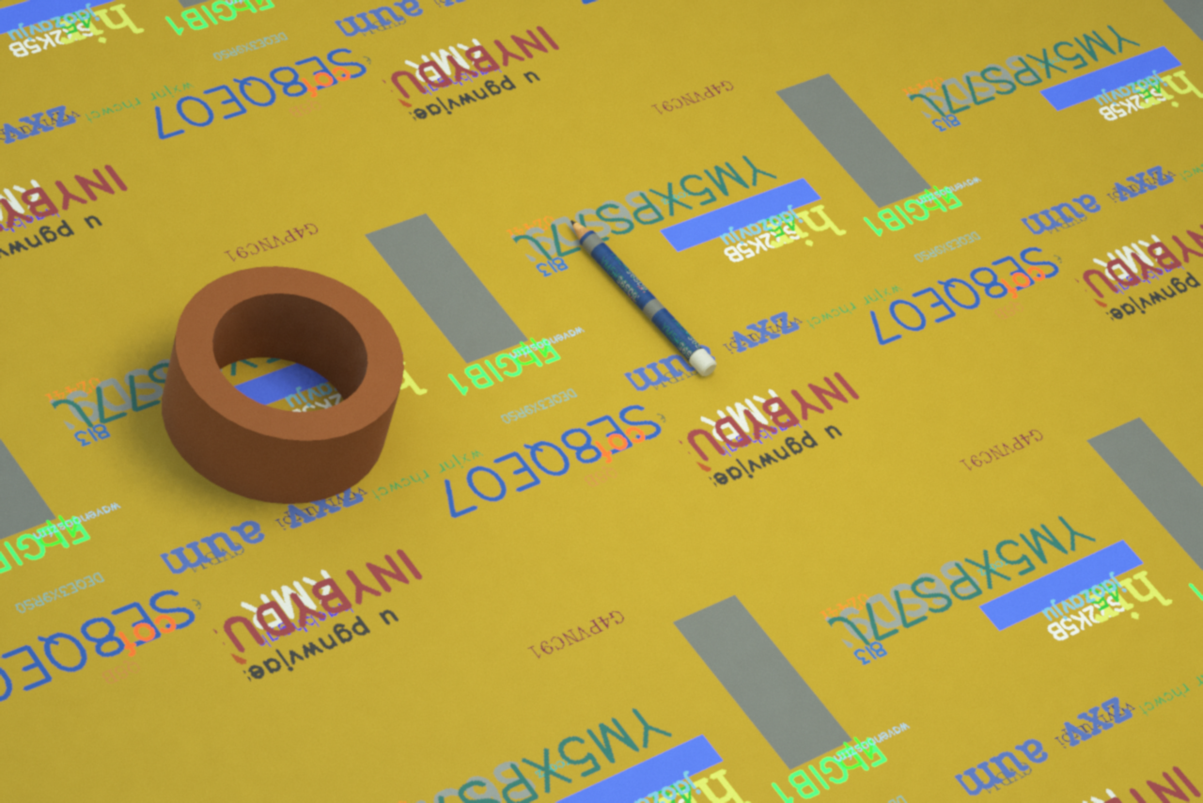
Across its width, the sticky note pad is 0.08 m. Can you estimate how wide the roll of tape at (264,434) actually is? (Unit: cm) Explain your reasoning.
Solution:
Depth ≈ 174.3 cm
Opposite edges: (170, 360), (393, 410)
Apparent size = √((393 - 170)² + (410 - 360)²) = 229 px
Focal length ≈ 3630 px
Physical size = depth × apparent size / focal length = 174.3 × 229 / 3630 = 11.0 cm
